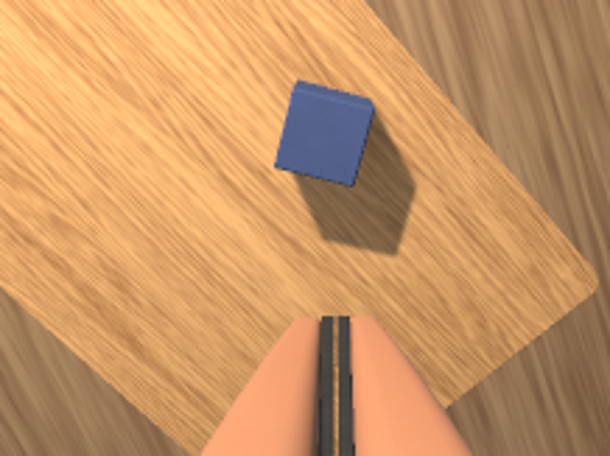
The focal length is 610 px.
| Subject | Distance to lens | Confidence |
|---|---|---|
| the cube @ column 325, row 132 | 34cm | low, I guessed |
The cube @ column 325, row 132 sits 26cm from the camera.
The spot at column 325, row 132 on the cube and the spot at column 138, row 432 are 20.7cm apart.
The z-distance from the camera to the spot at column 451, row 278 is 31.9cm.
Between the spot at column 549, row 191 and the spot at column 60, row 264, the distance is 25.3cm.
